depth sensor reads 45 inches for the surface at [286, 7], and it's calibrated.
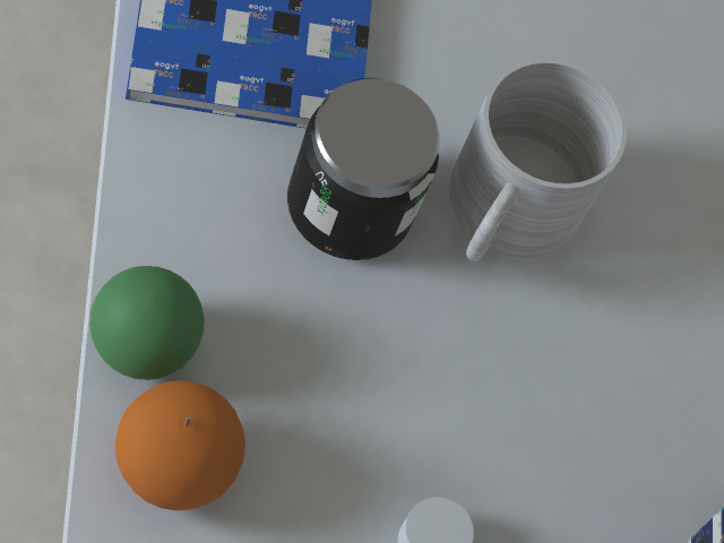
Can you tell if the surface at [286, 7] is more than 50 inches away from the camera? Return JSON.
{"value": false}
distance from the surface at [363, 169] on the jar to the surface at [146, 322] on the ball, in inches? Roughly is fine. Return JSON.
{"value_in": 5}
